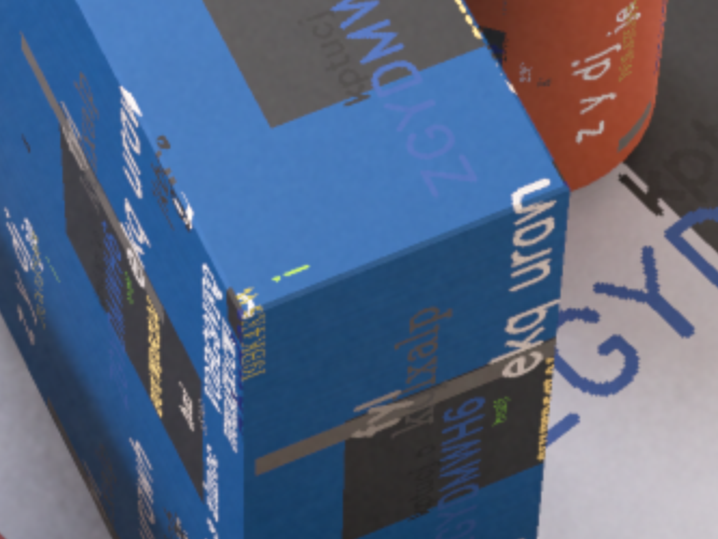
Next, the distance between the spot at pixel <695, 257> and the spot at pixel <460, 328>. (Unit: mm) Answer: 212
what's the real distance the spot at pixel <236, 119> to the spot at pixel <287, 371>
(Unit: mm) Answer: 46
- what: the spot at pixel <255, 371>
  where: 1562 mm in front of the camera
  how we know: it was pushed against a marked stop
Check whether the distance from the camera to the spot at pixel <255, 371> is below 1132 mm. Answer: no
